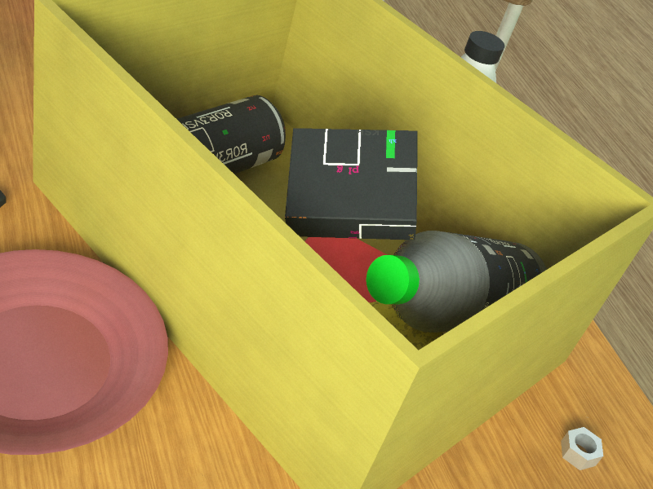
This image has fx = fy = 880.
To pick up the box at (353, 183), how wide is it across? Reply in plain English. I'd put it at 0.083 meters.
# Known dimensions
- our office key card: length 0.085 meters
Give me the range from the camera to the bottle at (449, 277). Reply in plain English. About 0.549 meters.
